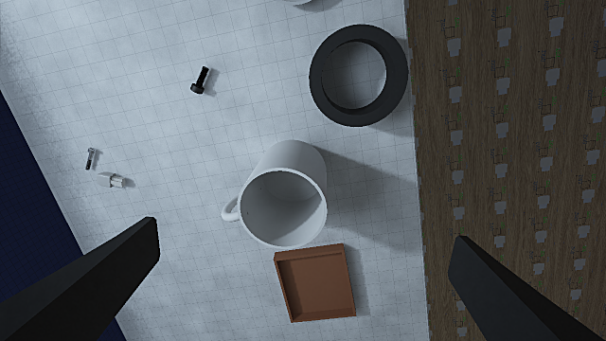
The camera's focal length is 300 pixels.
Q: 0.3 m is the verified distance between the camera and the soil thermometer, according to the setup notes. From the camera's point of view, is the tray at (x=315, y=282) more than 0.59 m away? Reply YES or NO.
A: NO.
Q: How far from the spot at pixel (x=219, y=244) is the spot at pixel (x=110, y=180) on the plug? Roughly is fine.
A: 0.17 m.
